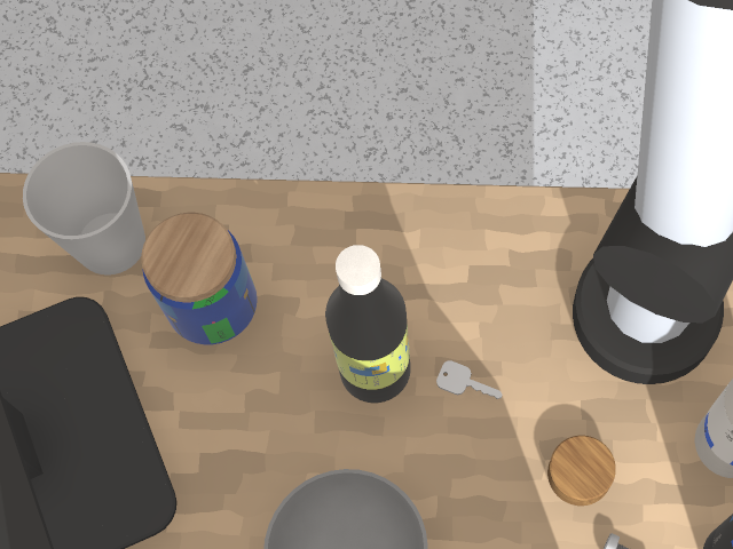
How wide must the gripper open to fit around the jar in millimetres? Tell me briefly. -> Something like 74 mm.
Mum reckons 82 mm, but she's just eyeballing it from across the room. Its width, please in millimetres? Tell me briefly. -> It's about 74 mm across.
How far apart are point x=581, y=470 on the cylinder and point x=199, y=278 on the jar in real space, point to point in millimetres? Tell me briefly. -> roughly 337 mm
